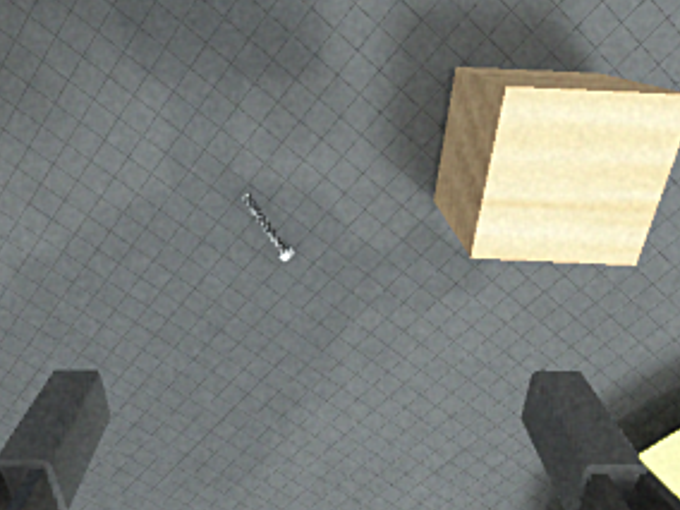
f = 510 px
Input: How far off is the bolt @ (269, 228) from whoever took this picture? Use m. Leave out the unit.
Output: 0.159
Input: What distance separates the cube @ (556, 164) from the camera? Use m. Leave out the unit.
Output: 0.118
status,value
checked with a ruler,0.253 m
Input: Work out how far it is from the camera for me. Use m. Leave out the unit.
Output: 0.253
